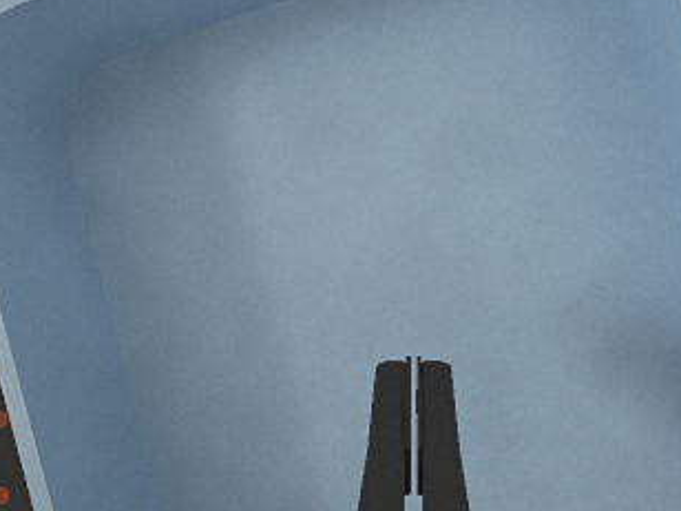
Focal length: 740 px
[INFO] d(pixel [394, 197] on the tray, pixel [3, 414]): 105 mm.
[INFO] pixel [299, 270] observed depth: 164 mm.
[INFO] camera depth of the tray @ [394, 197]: 159 mm.
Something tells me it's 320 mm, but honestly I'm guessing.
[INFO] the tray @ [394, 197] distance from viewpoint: 159 mm.
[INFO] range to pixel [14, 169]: 154 mm.
